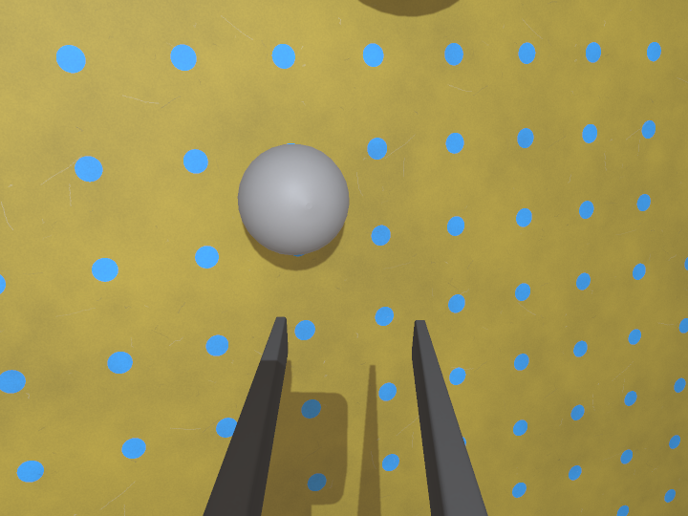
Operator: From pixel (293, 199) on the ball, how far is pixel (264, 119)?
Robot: 59 millimeters.
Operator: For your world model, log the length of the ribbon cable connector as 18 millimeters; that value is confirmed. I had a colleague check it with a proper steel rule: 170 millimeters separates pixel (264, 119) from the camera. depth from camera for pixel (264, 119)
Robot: 170 millimeters.
